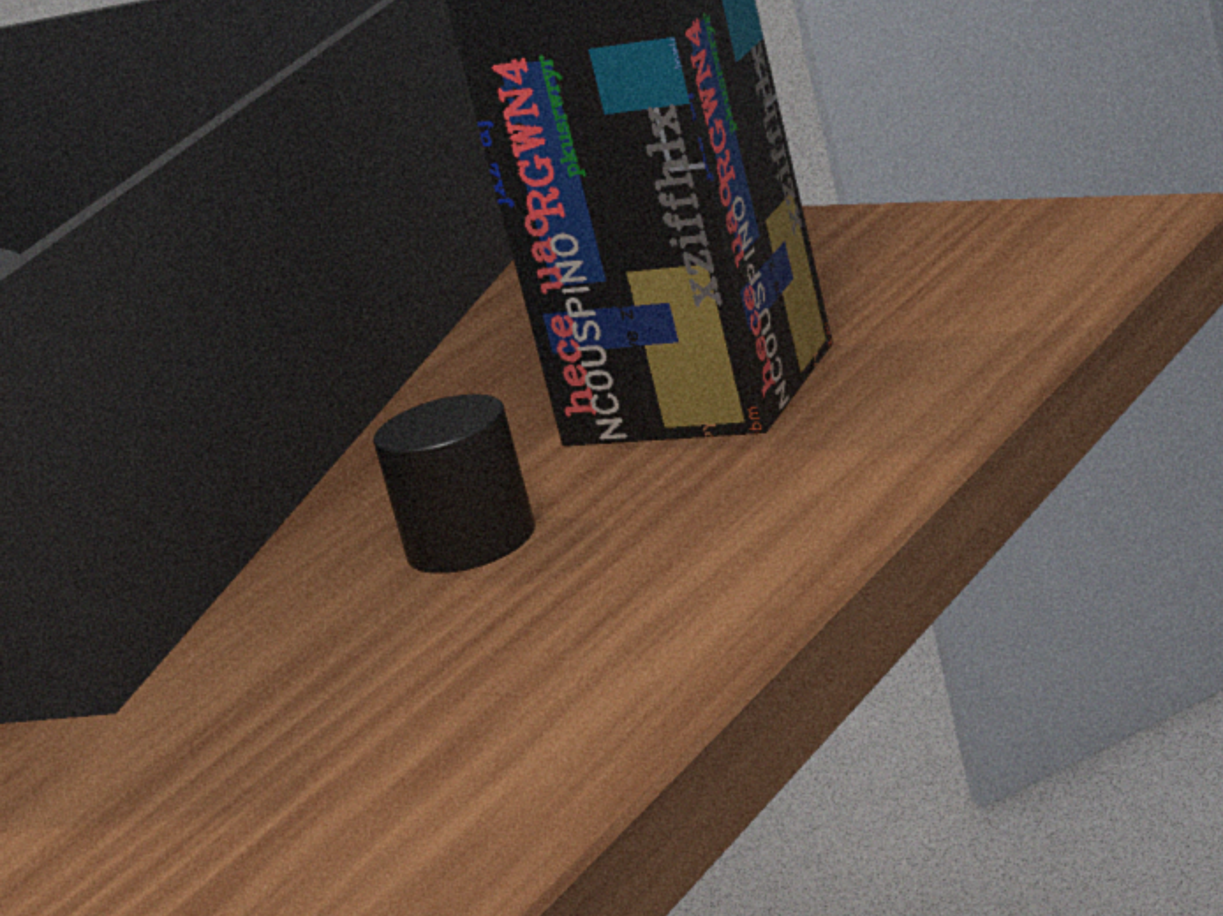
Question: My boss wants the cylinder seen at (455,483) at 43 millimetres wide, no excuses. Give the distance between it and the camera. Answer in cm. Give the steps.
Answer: Physical span ≈ 3.7 cm
Edge pixels: (391, 501), (518, 467)
Span in the image = √((518 - 391)² + (501 - 467)²) = 131 px
Focal length ≈ 2400 px
Depth = focal length · physical span / span in the image = 2400 · 3.7 / 131 = 67.8 cm
